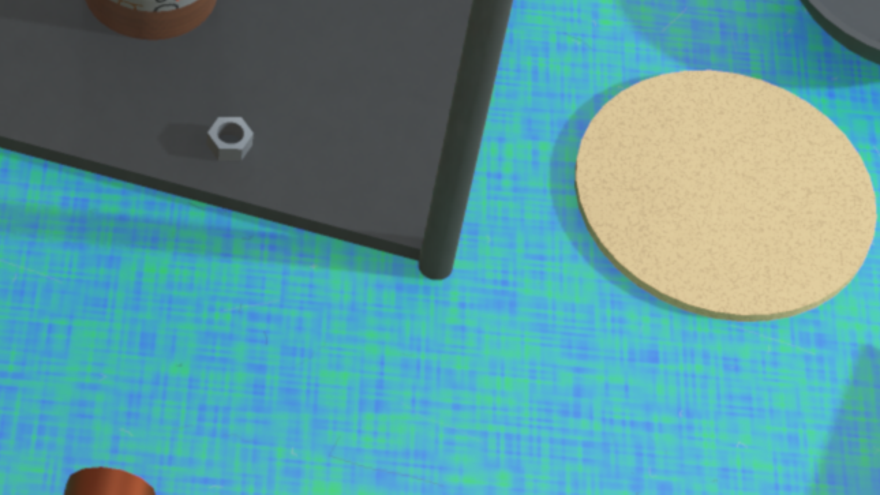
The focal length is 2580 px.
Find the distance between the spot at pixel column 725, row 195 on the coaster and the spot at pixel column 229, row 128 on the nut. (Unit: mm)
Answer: The distance is about 164 mm.
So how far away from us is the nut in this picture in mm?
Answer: It's about 839 mm away.
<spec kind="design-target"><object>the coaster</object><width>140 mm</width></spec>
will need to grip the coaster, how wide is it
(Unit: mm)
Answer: Roughly 98 mm.
